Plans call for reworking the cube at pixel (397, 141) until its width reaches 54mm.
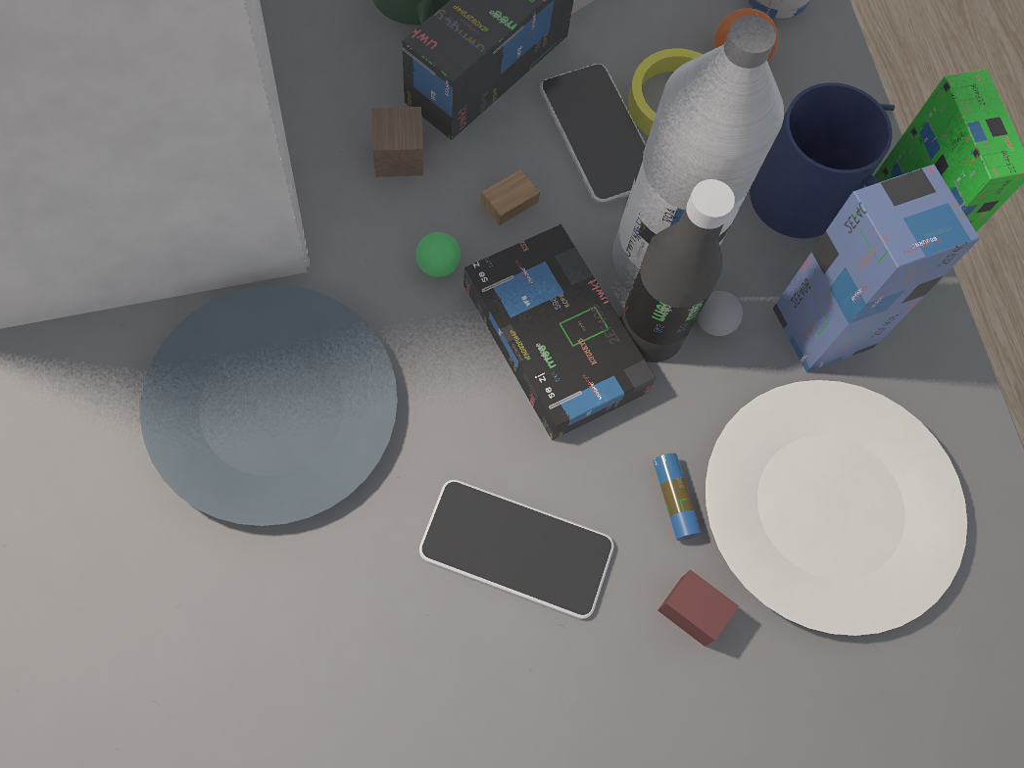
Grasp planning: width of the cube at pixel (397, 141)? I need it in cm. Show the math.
Distance from the camera ≈ 98.9 cm
Edge pixels: (372, 142), (422, 141)
Apparent span = √((422 − 372)² + (142 − 141)²) = 50 px
Focal length ≈ 1100 px
True span = distance from the camera × apparent span / focal length = 98.9 × 50 / 1100 = 4.5 cm
